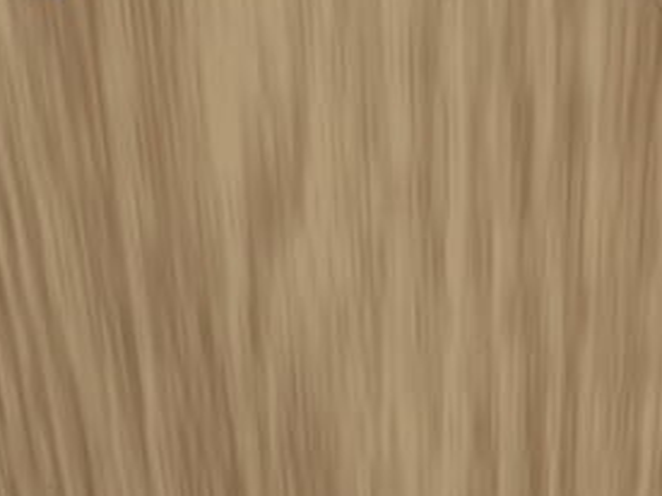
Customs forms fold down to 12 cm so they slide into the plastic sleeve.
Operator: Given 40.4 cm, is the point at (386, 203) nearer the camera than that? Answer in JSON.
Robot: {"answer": true}
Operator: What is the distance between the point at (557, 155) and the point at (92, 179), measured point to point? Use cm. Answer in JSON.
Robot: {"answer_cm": 8}
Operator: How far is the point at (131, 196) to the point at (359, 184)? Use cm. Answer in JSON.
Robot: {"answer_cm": 4}
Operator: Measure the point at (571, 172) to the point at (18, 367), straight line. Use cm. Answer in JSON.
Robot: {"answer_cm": 10.8}
